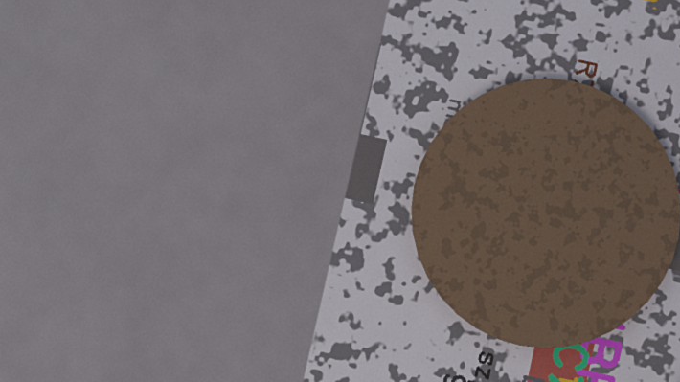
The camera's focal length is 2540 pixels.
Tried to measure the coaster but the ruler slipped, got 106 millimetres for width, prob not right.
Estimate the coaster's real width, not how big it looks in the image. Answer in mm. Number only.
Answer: 86
